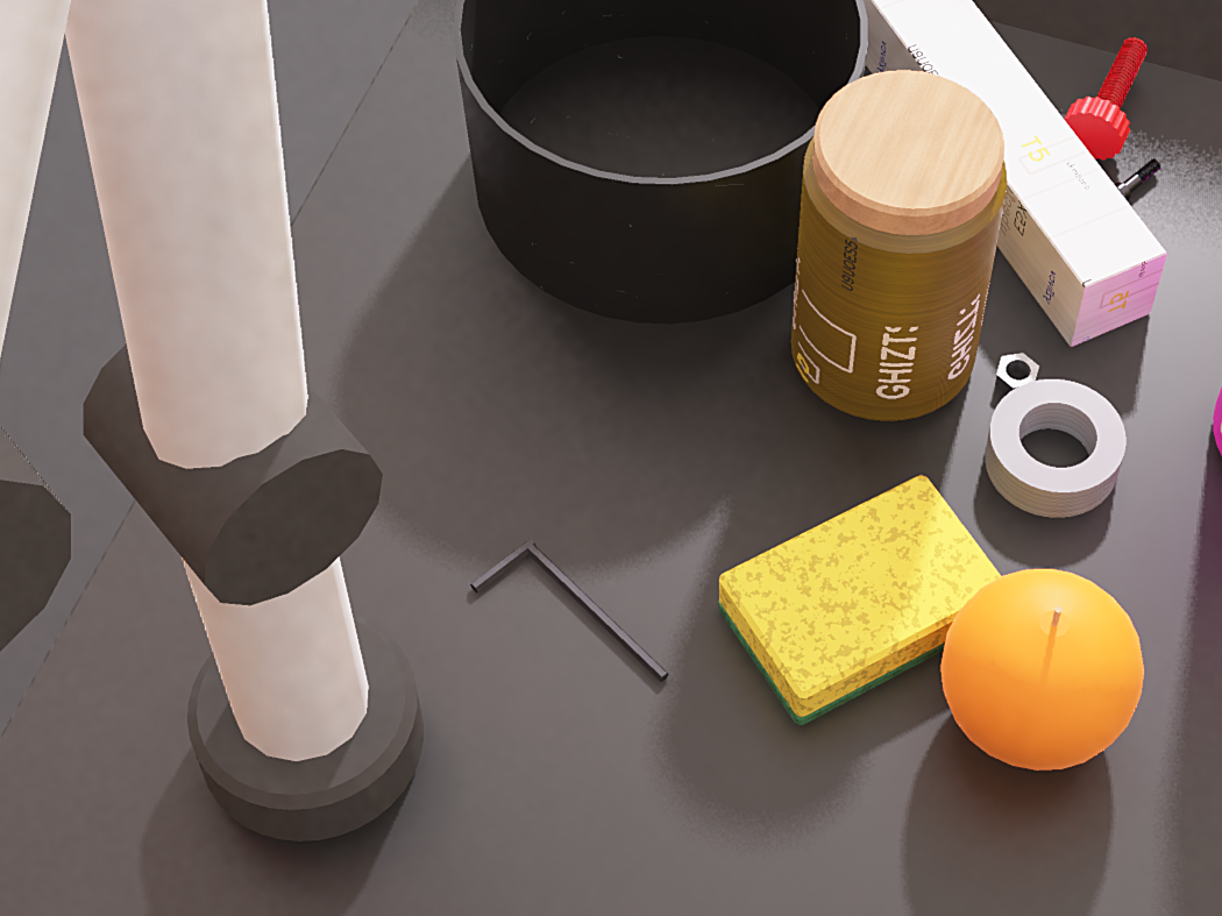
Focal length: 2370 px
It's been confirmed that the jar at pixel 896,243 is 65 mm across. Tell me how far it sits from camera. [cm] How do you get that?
True size = 6.5 cm (from the question)
Edge pixels: (798, 236), (994, 254)
Apparent size = sqrt((994 - 798)**2 + (254 - 236)**2) = 197 px
Distance from the camera = focal length * true size / apparent size = 2370 * 6.5 / 197 = 78.2 cm
